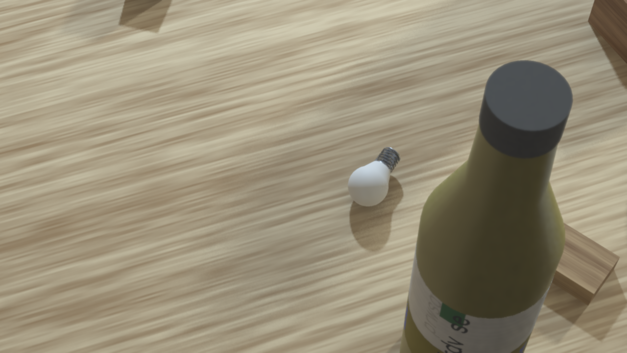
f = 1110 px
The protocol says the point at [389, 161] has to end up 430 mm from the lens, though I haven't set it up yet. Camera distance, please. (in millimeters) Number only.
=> 621
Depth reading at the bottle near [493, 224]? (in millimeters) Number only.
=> 420
